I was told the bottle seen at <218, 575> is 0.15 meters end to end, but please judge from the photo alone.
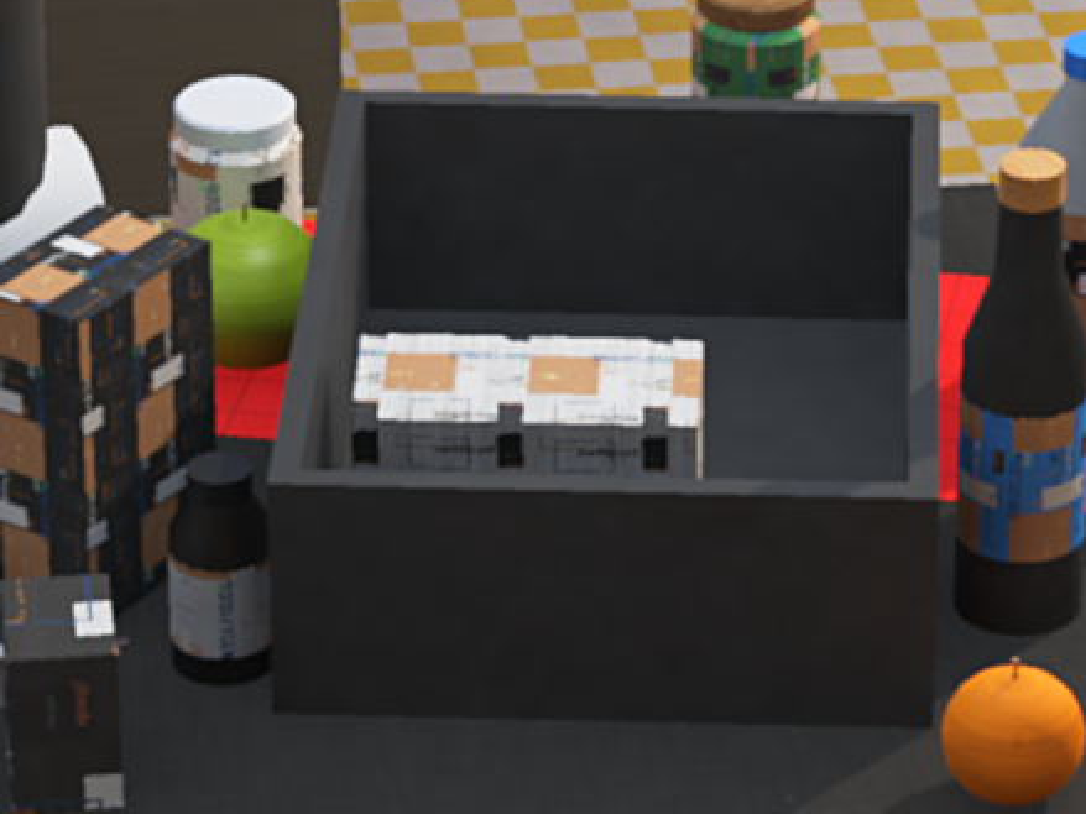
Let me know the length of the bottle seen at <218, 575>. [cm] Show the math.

Distance ≈ 300.4 cm
Edges: (215, 454), (221, 686)
Size in pixels = √((221 − 215)² + (686 − 454)²) = 232 px
Focal length ≈ 6590 px
True size = distance × size in pixels / focal length = 300.4 × 232 / 6590 = 10.6 cm
